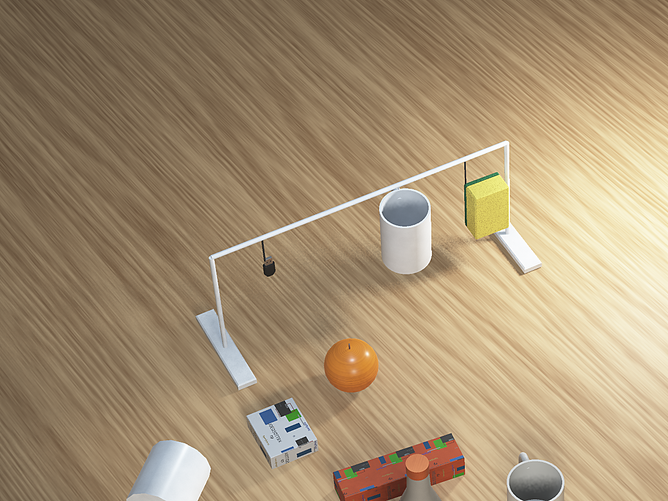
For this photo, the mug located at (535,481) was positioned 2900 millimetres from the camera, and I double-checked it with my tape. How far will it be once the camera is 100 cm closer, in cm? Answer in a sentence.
That would be 190 cm.
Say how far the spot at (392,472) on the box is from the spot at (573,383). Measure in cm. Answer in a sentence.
The vector from the spot at (392,472) on the box to the spot at (573,383) has a length of 32 cm.
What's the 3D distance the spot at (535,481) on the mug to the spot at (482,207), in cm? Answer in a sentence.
Measured in 3D, the distance from the spot at (535,481) on the mug to the spot at (482,207) is 46 cm.
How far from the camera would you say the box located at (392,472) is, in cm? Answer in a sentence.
The range from the camera to the box located at (392,472) is 293 cm.
